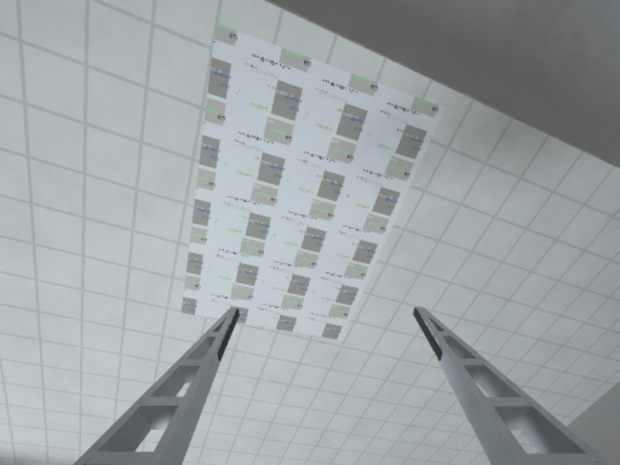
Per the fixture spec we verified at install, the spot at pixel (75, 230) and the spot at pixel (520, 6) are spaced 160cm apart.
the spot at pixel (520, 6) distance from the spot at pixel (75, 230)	160cm
